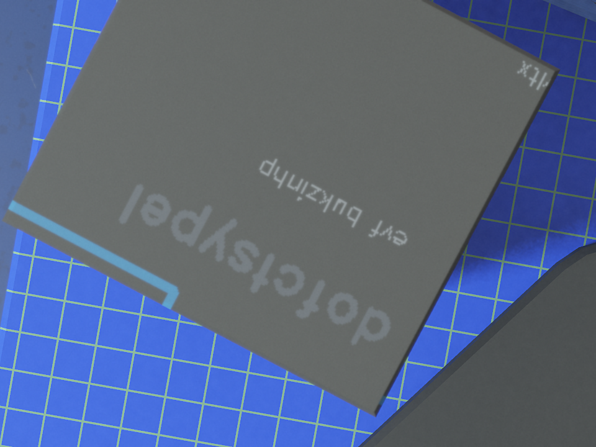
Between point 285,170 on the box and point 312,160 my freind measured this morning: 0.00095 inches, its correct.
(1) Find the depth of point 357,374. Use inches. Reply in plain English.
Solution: Estimated at 12.1 inches.
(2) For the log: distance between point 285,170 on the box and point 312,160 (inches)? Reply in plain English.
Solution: 0.00095 inches can't be right. It looks like about 0.2 inches.
